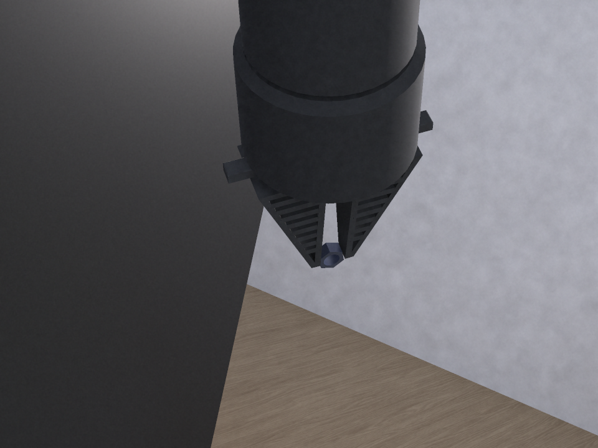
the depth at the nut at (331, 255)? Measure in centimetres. 58.7 cm
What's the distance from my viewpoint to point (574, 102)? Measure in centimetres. 274.1 cm
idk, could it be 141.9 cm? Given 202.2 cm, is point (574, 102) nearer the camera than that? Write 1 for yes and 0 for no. 0
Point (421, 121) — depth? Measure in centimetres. 52 cm
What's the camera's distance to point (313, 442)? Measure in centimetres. 246.3 cm
